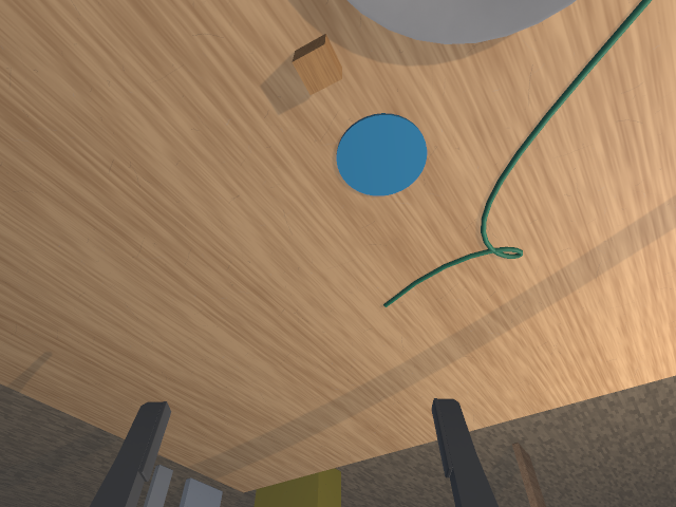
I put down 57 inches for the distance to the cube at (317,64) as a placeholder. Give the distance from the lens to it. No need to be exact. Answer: ~13 inches.
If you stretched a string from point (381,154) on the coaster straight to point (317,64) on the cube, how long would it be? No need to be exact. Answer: ~4 inches.
